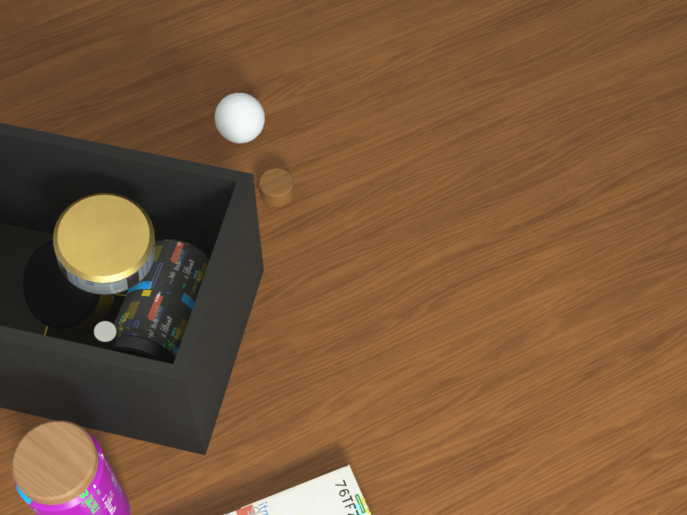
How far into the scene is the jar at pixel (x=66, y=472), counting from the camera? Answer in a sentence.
The jar at pixel (x=66, y=472) is at a depth of 0.802 m.
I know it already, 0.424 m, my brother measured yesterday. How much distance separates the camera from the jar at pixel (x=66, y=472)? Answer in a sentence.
The distance between the lens and the jar at pixel (x=66, y=472) is 0.424 m.
